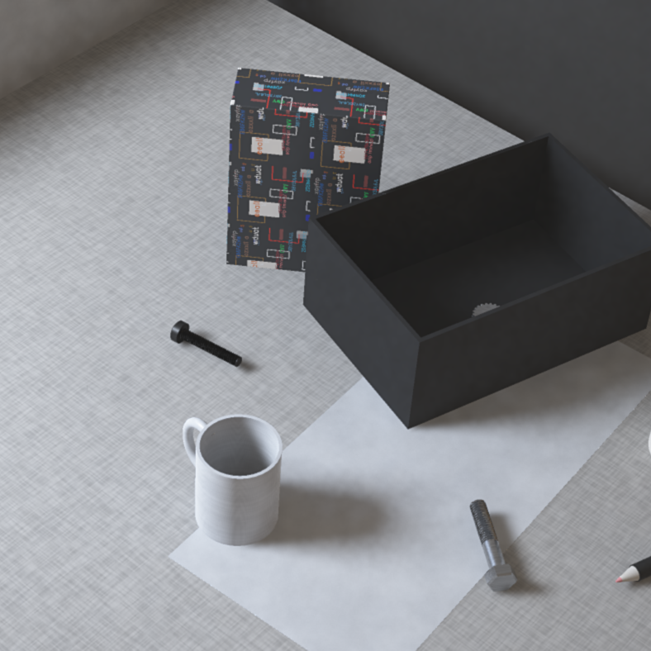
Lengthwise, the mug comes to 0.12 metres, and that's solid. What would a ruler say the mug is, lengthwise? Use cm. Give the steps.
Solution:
Real size ≈ 12.0 cm (your figure)
No estimate is needed, so the answer is 12.0 cm.
